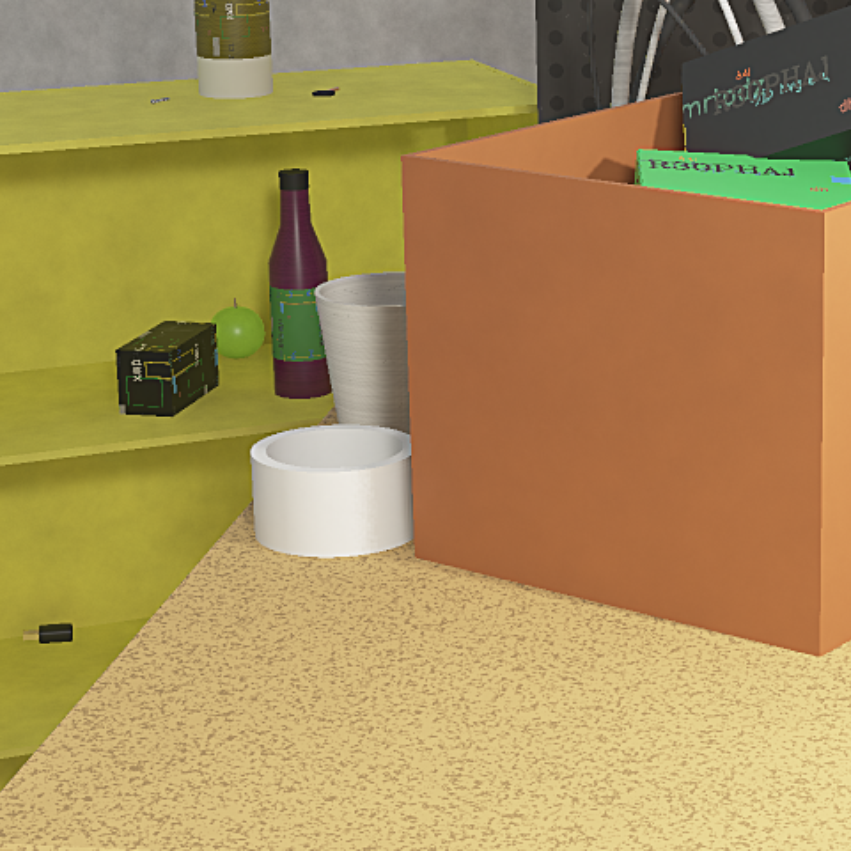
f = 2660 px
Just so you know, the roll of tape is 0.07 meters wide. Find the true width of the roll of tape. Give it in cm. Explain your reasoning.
Real size ~ 7.0 cm (given)
Answer: 7.0 cm
